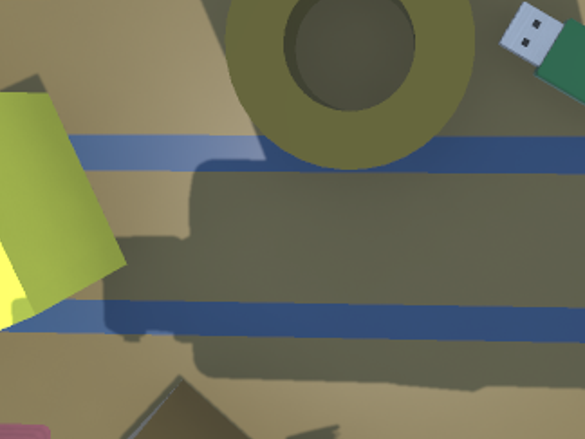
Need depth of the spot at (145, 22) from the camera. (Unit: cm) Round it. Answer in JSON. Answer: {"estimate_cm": 20}
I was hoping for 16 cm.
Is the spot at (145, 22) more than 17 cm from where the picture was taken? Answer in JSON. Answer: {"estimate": true}
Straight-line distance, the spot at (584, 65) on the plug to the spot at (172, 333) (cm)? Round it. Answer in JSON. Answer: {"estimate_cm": 13}
